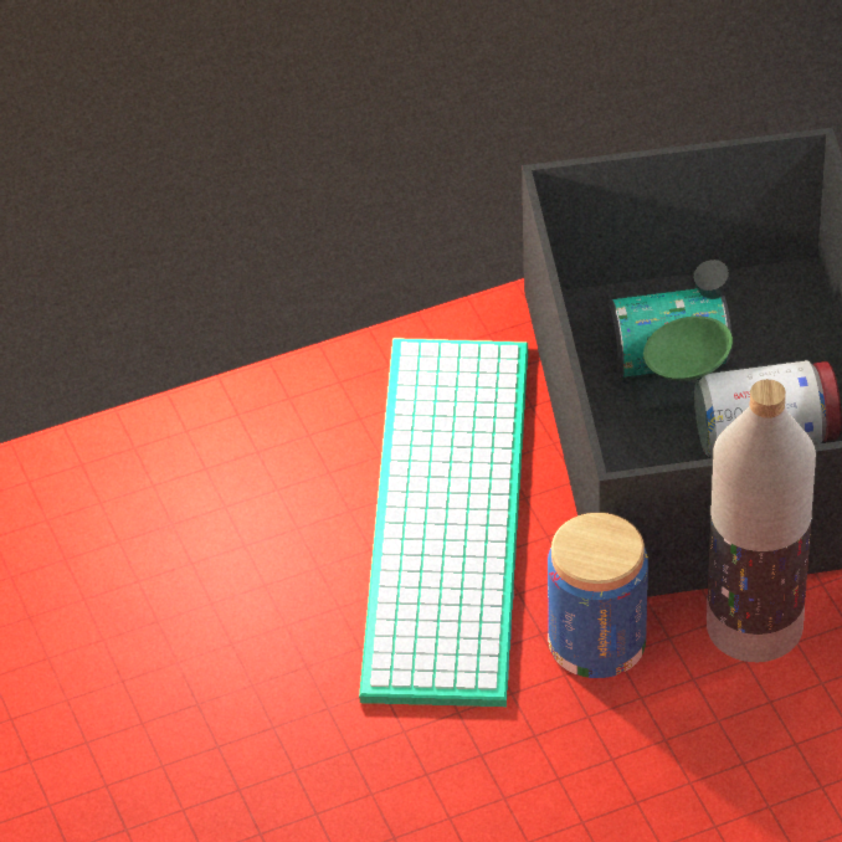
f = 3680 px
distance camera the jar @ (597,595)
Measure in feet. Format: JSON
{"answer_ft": 10.5}
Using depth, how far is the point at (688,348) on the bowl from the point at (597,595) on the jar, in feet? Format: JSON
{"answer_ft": 1.2}
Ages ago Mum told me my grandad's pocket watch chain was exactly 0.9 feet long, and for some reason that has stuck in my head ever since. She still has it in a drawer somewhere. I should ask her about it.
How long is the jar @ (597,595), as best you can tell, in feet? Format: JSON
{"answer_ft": 0.5}
